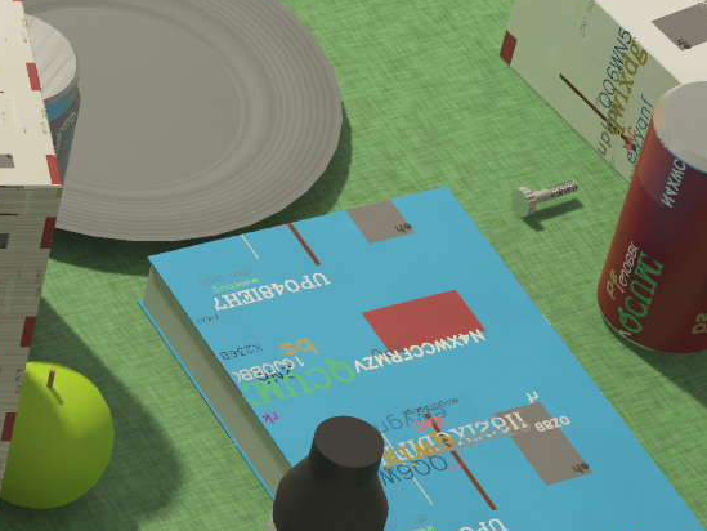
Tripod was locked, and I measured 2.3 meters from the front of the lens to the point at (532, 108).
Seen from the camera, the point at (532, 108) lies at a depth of 2.3 meters.
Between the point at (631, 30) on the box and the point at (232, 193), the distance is 0.21 meters.
